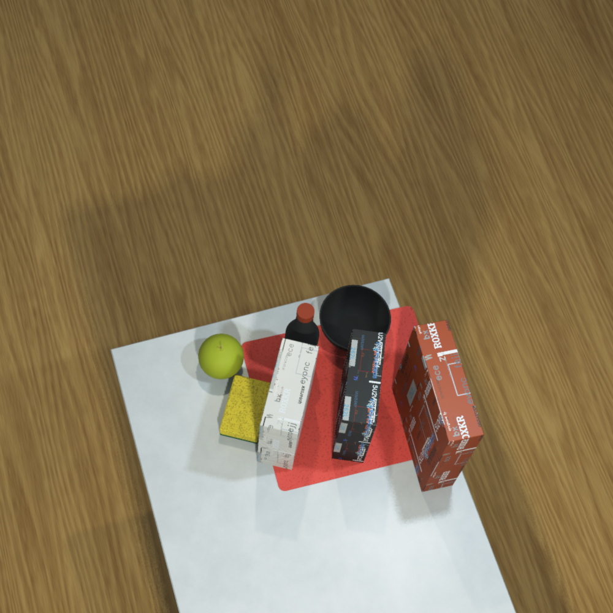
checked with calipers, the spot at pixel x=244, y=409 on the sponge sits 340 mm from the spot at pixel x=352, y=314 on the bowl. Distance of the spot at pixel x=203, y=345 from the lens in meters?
2.42
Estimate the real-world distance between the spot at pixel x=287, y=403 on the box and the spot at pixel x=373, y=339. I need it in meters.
0.22
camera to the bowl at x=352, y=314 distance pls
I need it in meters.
2.55
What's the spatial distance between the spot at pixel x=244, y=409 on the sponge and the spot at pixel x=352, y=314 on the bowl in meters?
0.34
